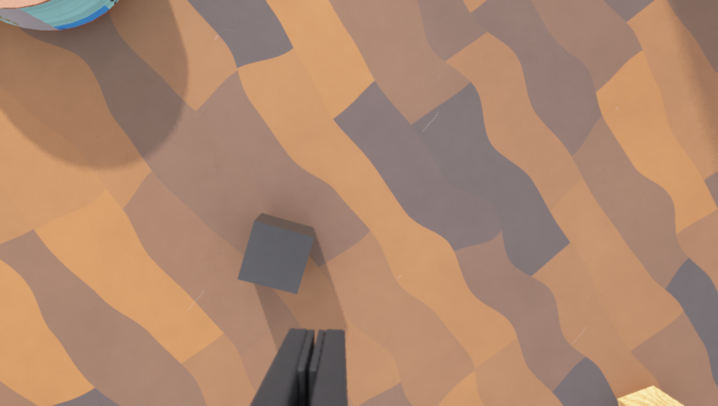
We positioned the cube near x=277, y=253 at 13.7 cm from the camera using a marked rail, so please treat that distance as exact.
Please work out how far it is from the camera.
13.7 cm
